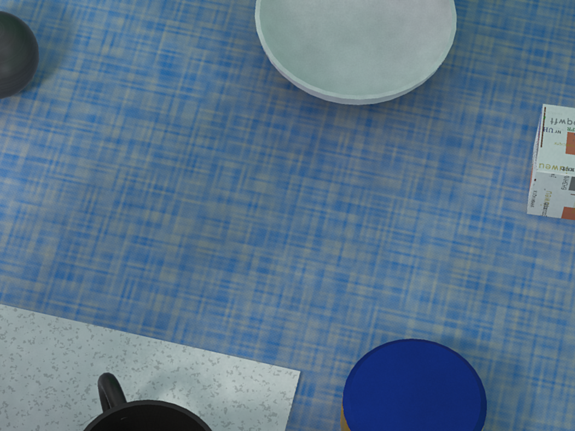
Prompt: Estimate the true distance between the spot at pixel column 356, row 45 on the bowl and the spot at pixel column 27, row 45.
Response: 0.7 feet

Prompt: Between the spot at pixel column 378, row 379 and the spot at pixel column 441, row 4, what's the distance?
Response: 0.9 feet

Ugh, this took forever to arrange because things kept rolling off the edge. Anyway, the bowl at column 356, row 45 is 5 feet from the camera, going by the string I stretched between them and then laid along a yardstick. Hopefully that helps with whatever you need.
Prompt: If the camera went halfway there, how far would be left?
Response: 2.5 feet

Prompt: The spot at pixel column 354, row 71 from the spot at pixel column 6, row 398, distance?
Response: 1 foot

